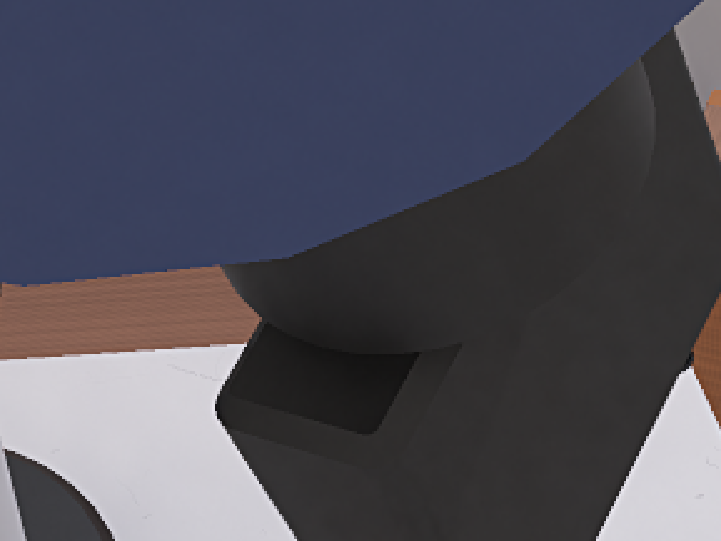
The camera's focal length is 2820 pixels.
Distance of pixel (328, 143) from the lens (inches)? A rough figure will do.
10 in
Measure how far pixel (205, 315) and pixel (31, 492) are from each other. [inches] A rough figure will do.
10 in
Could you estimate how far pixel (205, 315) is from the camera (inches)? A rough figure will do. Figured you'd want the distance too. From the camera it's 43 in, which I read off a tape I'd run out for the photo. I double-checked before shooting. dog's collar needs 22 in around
43 in
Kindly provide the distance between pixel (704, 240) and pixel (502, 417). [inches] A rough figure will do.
2 in
